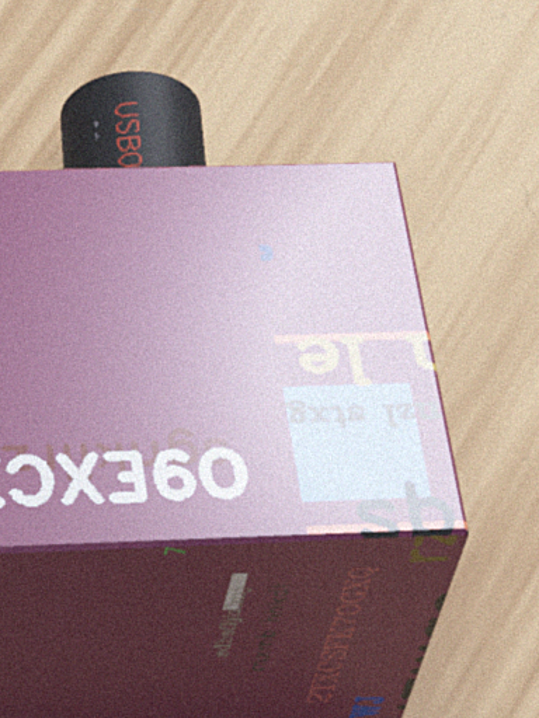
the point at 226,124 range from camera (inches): 29.8
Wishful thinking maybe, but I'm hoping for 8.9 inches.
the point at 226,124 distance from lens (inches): 29.8
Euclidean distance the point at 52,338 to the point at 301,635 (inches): 2.5
